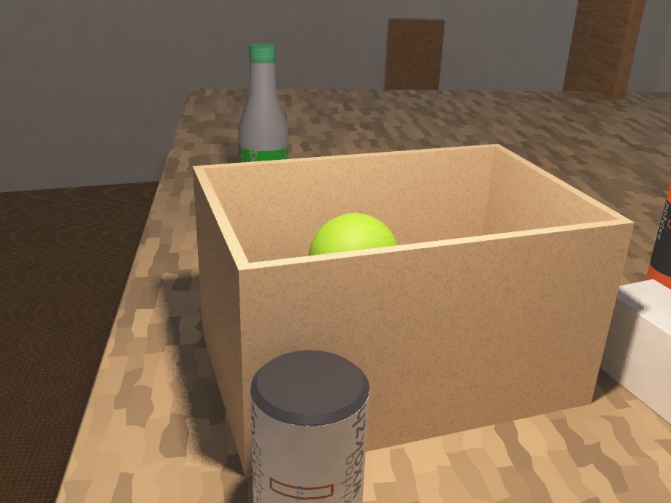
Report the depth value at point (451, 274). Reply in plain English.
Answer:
19.2 in, roughly.
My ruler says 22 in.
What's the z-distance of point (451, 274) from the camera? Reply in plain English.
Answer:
It's 22 in.
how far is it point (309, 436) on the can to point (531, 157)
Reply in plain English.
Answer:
41.5 in
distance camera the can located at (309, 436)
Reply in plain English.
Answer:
The depth is 18.3 in.
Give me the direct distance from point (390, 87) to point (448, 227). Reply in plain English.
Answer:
It comes to 108.4 in.
